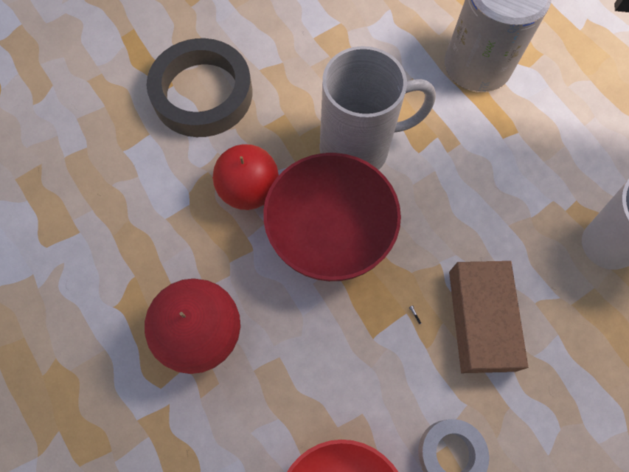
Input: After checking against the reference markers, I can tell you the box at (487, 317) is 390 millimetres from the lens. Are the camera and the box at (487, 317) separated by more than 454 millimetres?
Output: no
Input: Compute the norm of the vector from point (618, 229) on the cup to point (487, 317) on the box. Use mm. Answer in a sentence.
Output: The segment joining point (618, 229) on the cup and point (487, 317) on the box has a length of 107 millimetres.
